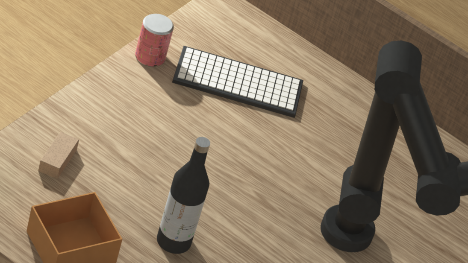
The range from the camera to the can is 397 centimetres.
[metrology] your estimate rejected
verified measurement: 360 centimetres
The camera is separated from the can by 360 centimetres.
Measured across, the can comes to 7 centimetres.
